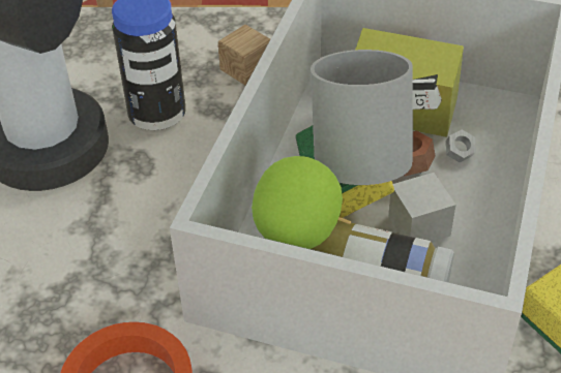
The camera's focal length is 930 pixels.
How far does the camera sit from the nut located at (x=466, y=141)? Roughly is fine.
91 cm
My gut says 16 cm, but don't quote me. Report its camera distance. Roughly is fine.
91 cm
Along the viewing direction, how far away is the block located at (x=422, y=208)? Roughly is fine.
81 cm
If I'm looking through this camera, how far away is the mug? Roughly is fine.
73 cm
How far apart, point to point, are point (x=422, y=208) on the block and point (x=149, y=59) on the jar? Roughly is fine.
29 cm
